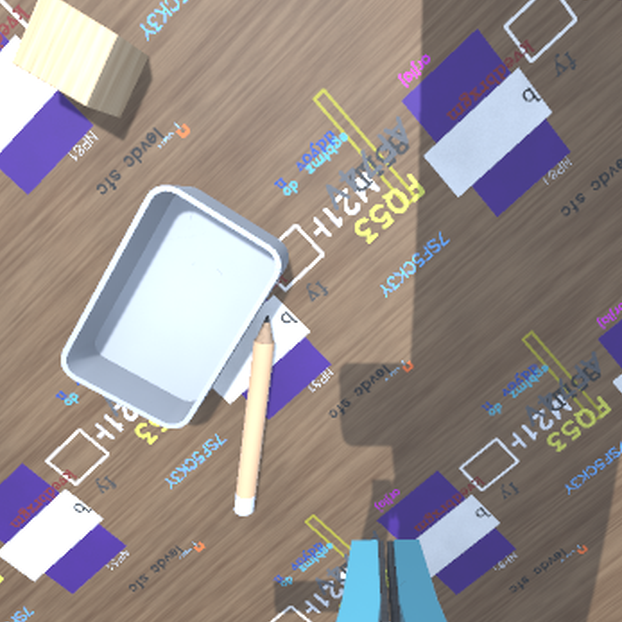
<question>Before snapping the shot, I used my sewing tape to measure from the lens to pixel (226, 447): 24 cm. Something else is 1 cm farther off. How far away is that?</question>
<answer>25 cm</answer>
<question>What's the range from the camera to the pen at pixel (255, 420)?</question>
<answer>22.5 cm</answer>
